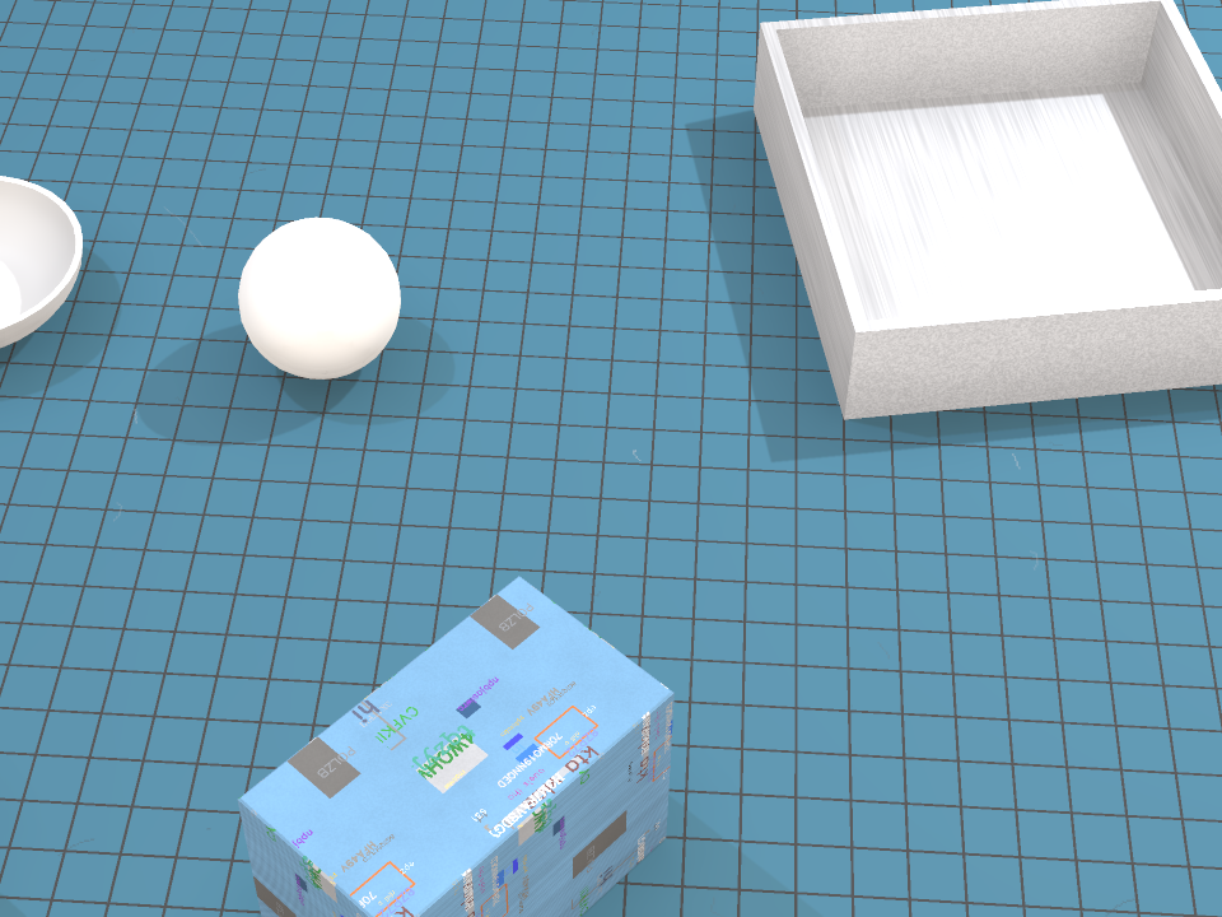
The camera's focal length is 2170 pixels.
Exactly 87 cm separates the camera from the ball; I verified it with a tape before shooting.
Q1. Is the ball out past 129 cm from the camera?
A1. No

